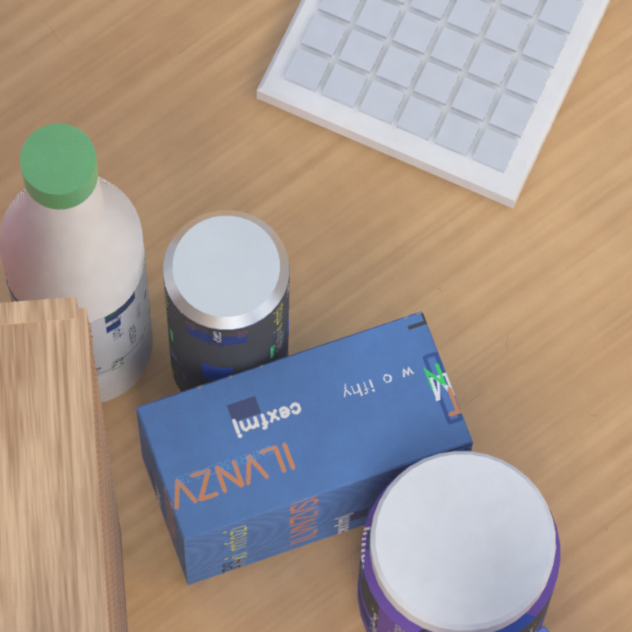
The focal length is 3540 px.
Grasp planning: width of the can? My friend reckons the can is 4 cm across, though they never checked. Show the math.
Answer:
Distance ≈ 148.4 cm
Edge pixels: (165, 303), (289, 293)
Apparent size = √((289 - 165)² + (303 - 293)²) = 124 px
Actual size = distance × apparent size / focal length = 148.4 × 124 / 3540 = 5.2 cm
